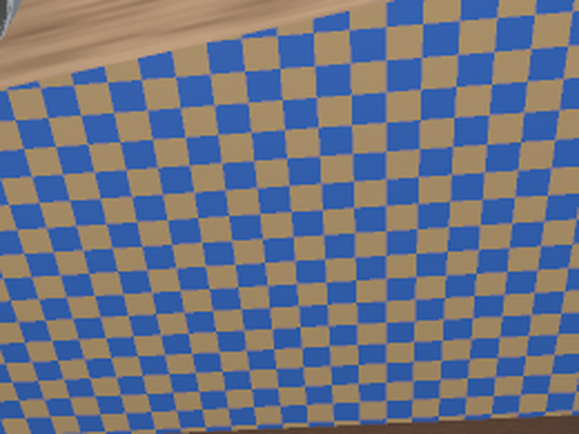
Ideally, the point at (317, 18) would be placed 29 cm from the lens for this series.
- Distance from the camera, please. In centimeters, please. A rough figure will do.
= 26
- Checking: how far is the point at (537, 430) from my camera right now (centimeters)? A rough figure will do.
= 157
